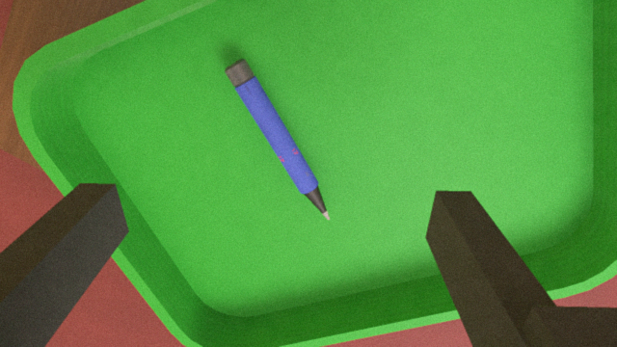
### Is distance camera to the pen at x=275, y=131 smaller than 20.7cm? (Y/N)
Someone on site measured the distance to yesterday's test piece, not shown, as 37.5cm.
Y

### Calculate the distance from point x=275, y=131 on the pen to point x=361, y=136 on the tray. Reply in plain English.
roughly 4.1cm

